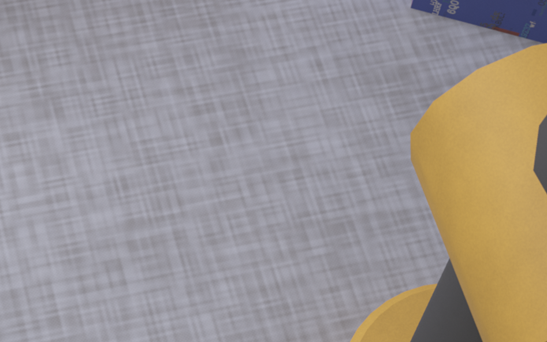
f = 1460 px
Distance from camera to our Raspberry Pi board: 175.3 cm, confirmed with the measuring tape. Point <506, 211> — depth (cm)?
46.3 cm
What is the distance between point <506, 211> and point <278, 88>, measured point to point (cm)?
28.7 cm
